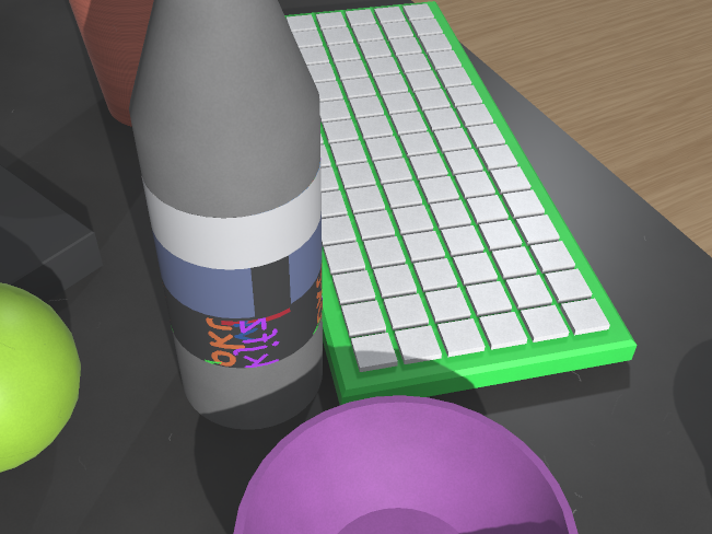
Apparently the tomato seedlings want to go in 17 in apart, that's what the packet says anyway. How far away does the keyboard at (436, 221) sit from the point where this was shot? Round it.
17 in.
